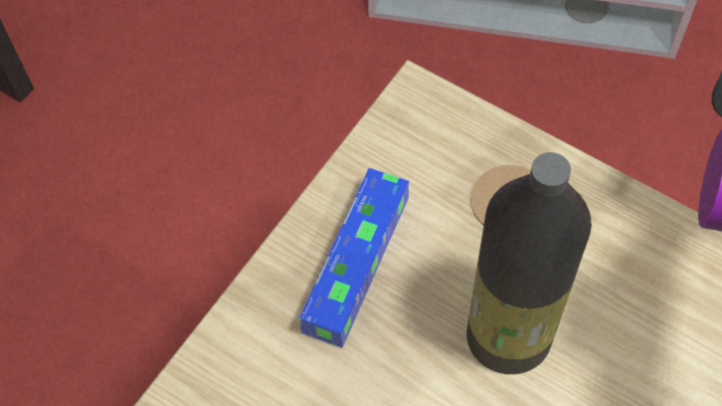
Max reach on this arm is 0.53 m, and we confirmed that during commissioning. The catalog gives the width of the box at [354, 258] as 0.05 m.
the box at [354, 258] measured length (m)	0.19
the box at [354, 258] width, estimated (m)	0.05
